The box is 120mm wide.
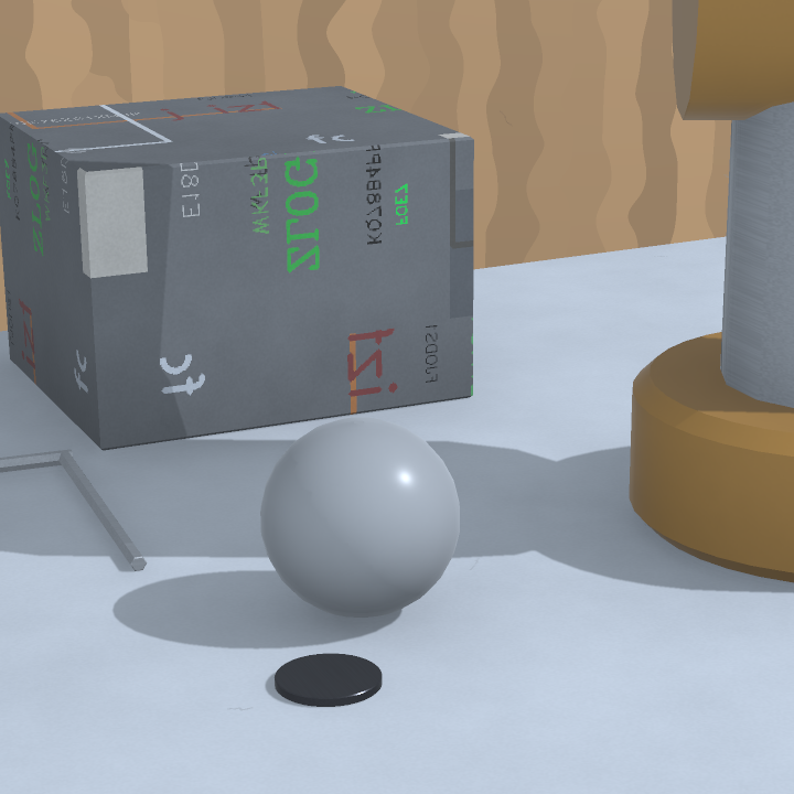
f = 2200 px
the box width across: 120mm
